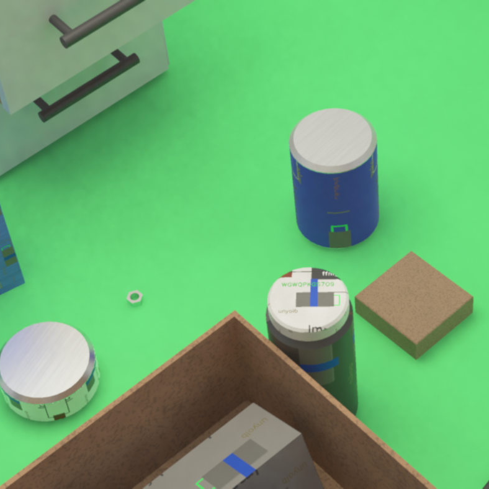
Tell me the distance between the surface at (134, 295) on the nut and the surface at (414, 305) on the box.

~246 millimetres

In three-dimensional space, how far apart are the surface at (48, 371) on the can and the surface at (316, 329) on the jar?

~259 millimetres

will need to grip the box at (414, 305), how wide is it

~75 millimetres

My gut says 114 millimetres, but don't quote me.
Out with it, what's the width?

~75 millimetres

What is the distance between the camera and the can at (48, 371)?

~1290 millimetres

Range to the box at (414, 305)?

~1294 millimetres

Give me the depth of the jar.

~1139 millimetres

